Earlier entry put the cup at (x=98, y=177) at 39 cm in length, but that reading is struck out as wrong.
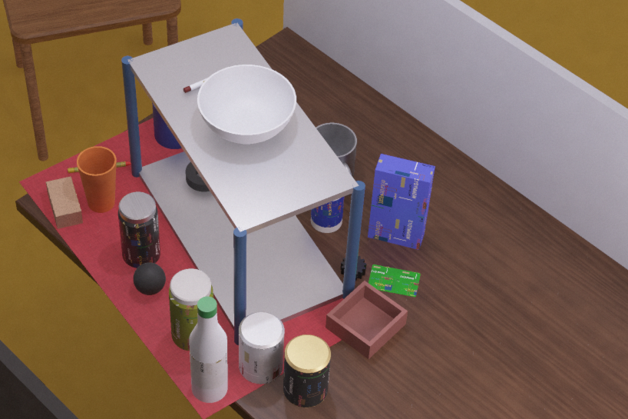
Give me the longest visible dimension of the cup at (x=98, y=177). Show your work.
Depth ≈ 251.8 cm
Edge pixels: (96, 146), (96, 211)
Size in pixels = 211 - 146 = 65 px
Focal length ≈ 1390 px
Real size = depth * size in pixels / focal length = 251.8 * 65 / 1390 = 11.8 cm
